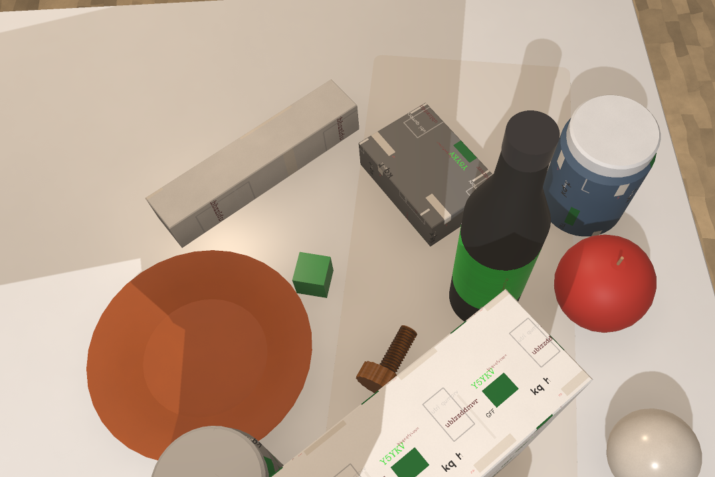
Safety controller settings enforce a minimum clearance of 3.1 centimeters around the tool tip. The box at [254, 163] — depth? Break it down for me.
Actual size ≈ 5.2 cm
Opposite edges: (241, 137), (273, 185)
Size in pixels = sqrt((273 - 241)^2 + (185 - 137)^2) = 58 px
Focal length ≈ 660 px
Depth = focal length * actual size / size in pixels = 660 * 5.2 / 58 = 59.2 cm
